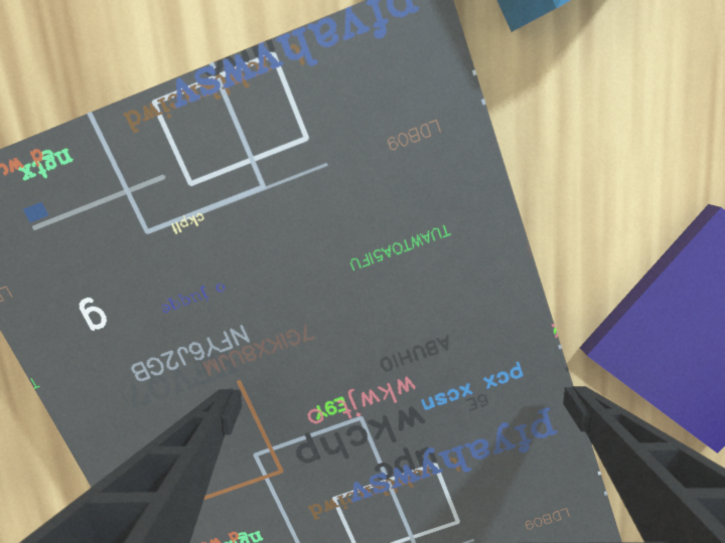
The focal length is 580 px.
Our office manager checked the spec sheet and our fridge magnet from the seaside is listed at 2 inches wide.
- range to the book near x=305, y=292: 6 inches
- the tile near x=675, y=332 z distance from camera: 7 inches
